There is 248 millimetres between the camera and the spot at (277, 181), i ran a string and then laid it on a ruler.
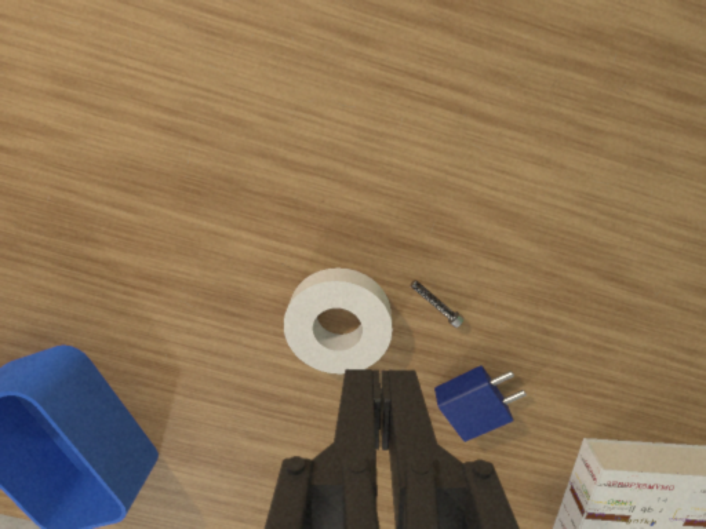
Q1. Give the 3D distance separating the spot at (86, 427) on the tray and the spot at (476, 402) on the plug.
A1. 267 millimetres

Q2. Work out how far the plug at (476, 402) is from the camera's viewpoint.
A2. 279 millimetres

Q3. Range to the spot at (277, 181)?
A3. 248 millimetres

